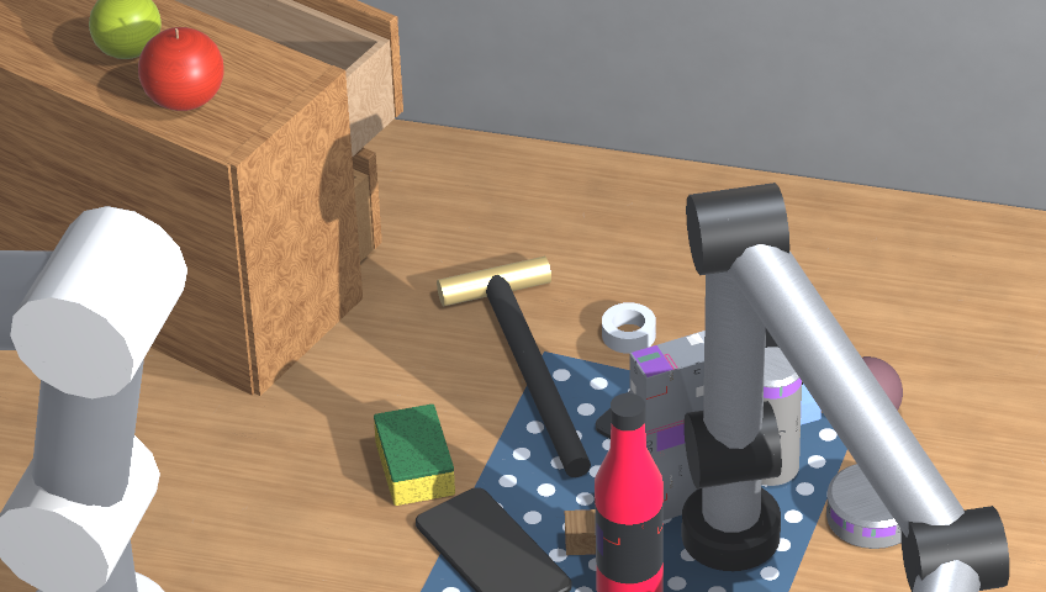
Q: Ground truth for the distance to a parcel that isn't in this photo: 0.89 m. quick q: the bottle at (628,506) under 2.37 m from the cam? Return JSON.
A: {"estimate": false}
